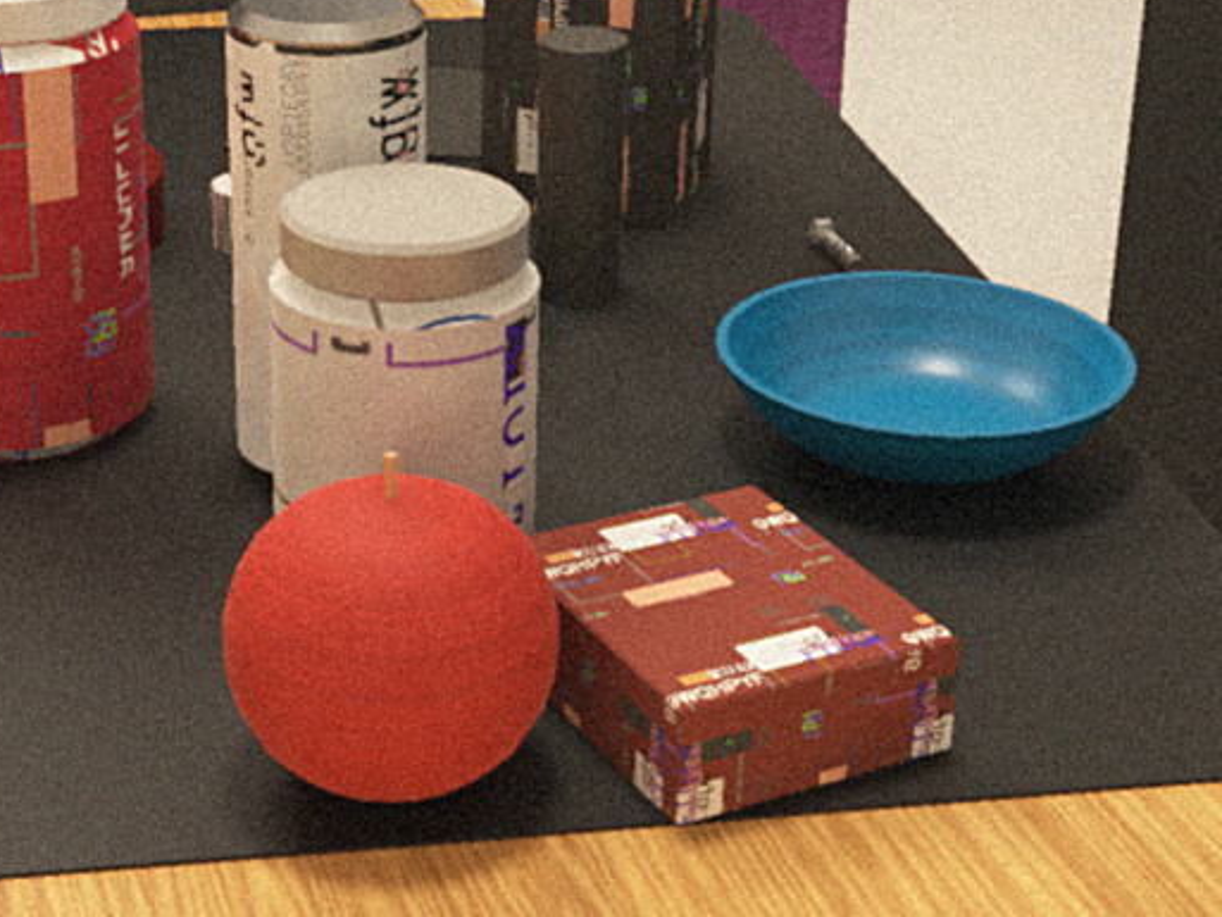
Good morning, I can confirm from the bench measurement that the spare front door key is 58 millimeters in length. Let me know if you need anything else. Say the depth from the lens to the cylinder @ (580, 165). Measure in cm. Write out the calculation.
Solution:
Real span ≈ 9.0 cm
Edges: (578, 306), (584, 27)
Span in the image = √((584 - 578)² + (306 - 27)²) = 279 px
Focal length ≈ 2600 px
Distance from the camera = focal length · real span / span in the image = 2600 · 9.0 / 279 = 83.9 cm
